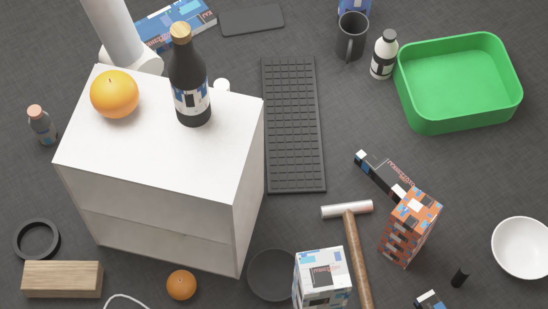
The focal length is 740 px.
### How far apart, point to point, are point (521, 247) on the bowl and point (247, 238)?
roughly 0.577 m

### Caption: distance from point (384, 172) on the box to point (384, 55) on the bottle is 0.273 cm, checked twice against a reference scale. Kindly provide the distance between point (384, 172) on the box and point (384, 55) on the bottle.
That 0.273 cm doesn't fit this picture. I'd estimate 0.273 m.

